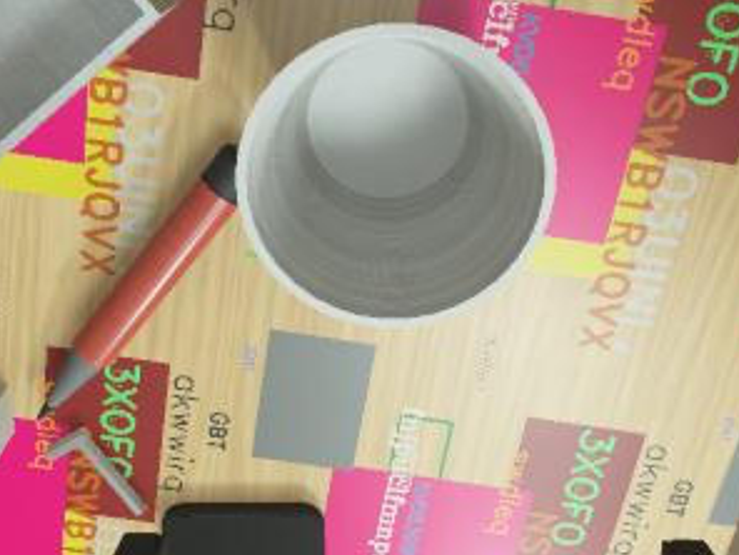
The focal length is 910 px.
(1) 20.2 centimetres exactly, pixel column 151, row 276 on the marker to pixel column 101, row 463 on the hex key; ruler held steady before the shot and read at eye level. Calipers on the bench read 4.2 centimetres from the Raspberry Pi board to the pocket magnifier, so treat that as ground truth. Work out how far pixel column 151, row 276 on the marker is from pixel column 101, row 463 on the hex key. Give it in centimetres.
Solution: It's 20.2 centimetres, as stated.
